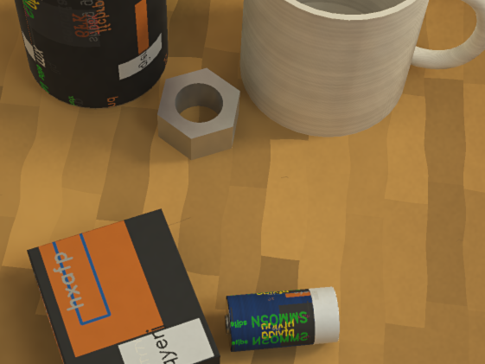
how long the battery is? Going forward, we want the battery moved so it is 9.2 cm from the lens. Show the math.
Depth ~ 48.5 cm
Edge pixels: (224, 324), (338, 313)
Apparent span = sqrt((338 - 224)**2 + (324 - 313)**2) = 115 px
Focal length ~ 1070 px
Physical span = depth * apparent span / focal length = 48.5 * 115 / 1070 = 5.2 cm
